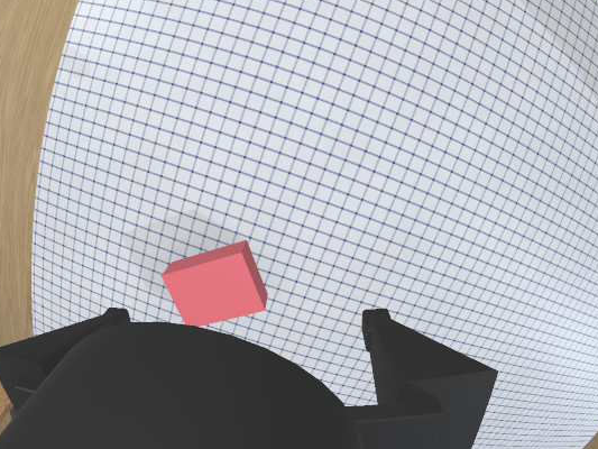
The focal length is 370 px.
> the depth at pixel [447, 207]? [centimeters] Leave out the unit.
23
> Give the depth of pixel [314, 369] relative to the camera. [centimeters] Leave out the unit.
27.2
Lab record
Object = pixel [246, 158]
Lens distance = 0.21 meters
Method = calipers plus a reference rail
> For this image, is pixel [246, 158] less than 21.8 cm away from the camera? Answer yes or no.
Yes.
